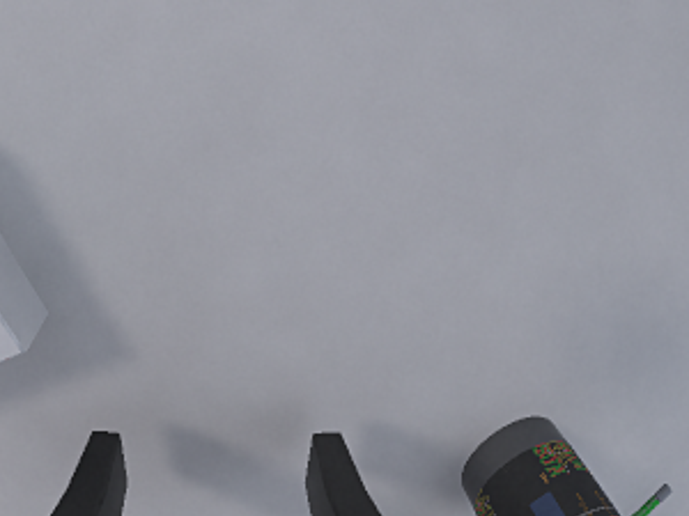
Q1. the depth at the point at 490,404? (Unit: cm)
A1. 16.7

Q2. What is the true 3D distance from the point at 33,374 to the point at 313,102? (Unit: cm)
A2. 11.1

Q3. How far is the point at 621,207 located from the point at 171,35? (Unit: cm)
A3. 14.5

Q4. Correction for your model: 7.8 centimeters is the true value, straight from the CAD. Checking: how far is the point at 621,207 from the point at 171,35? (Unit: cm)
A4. 7.8

